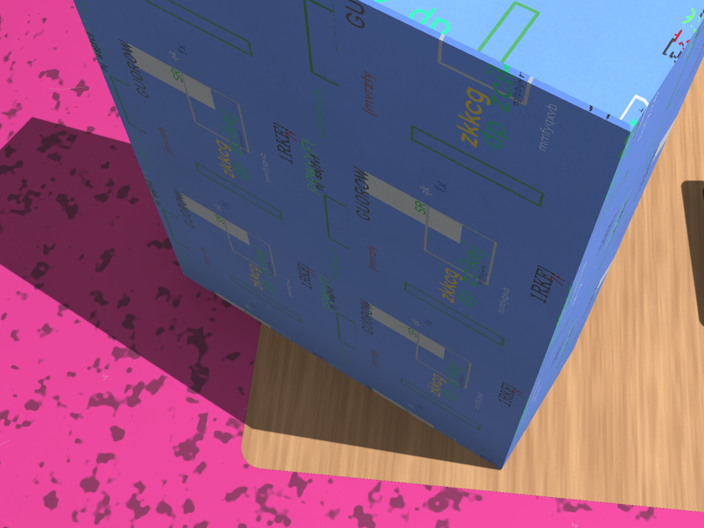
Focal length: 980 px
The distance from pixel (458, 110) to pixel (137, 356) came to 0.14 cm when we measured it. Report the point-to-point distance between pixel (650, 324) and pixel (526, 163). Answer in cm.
20.6 cm
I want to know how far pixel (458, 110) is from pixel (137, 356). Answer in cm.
I think there's been a mix-up: it looks like 22.2 cm, not 0.14 cm.
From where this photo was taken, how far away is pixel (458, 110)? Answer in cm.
19.1 cm
